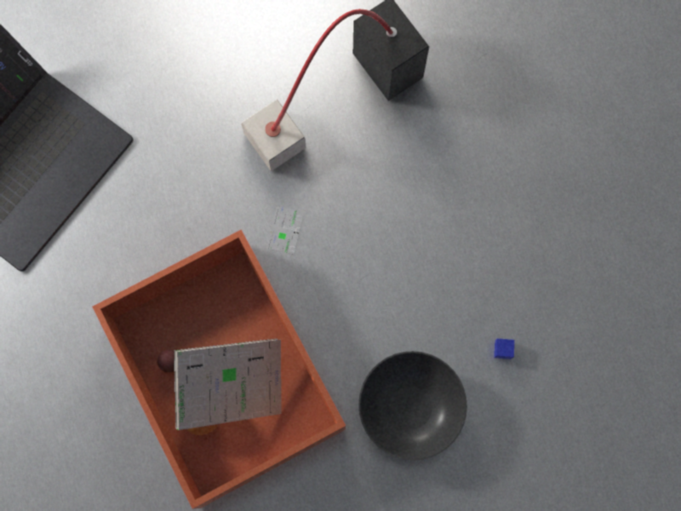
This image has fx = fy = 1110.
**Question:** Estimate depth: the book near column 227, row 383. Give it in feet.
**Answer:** ~6.5 ft.

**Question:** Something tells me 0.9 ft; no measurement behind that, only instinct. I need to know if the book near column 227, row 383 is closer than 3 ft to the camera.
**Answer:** No.

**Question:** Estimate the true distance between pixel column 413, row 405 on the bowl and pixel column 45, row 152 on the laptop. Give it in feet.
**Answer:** ~2.8 ft.

